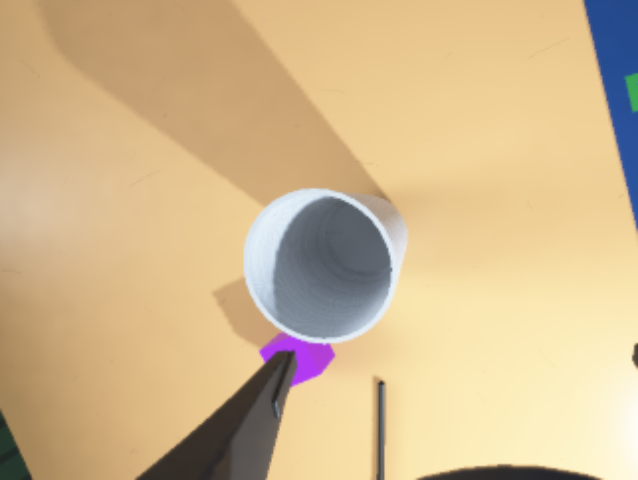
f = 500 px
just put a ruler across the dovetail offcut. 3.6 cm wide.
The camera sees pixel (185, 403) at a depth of 47.4 cm.
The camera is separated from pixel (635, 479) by 34.9 cm.
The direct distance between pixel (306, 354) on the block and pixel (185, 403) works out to 14.6 cm.
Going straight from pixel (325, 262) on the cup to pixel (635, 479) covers 29.8 cm.
